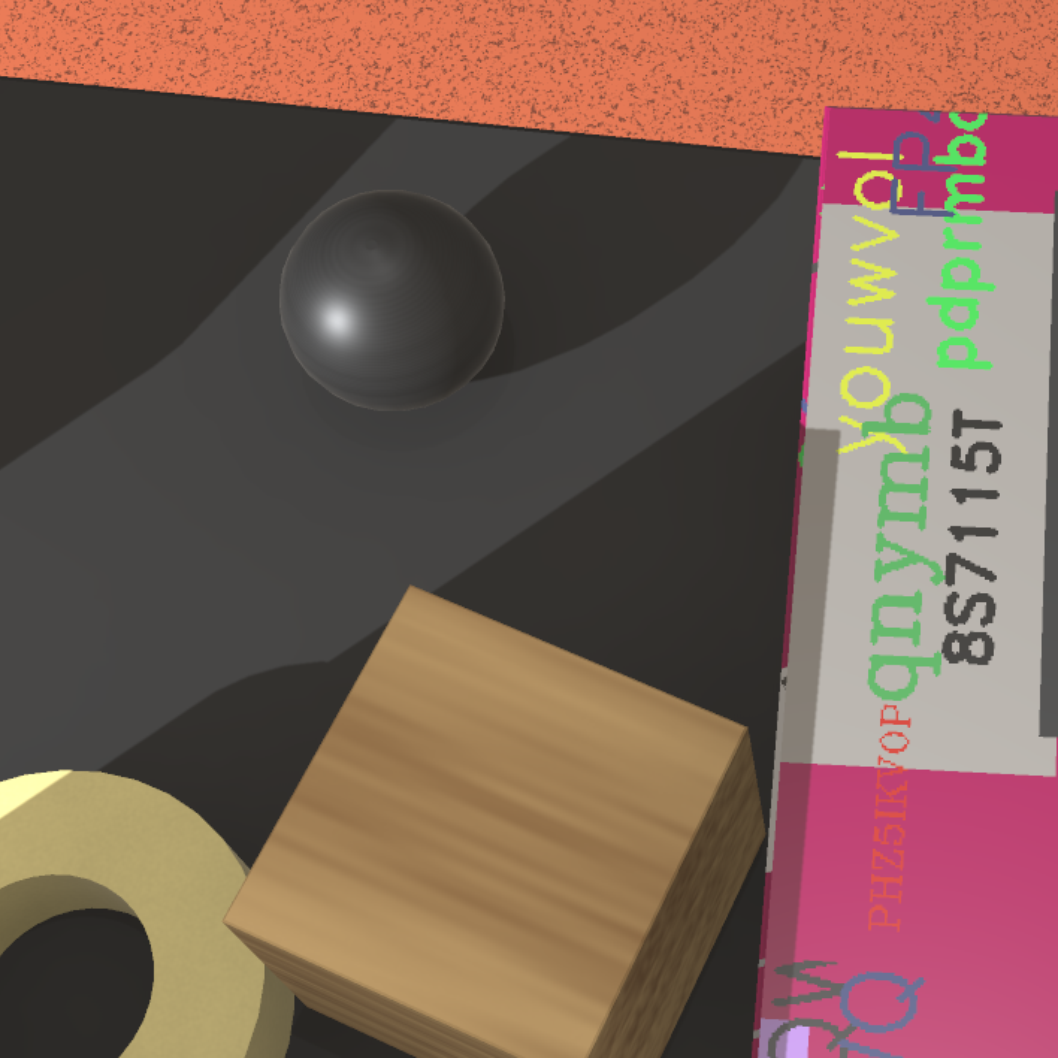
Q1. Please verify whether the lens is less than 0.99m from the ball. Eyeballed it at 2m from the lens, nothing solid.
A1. yes

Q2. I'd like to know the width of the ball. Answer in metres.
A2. 0.03

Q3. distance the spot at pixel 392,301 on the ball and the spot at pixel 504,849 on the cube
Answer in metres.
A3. 0.1

